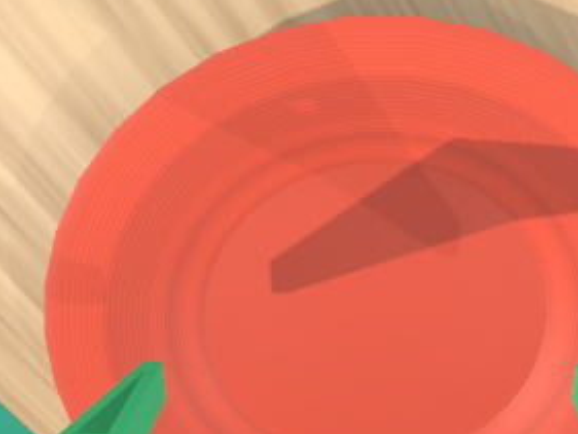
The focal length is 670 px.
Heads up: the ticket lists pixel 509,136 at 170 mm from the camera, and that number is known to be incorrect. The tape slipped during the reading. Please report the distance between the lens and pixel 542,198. 155 mm.
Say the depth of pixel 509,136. 148 mm.
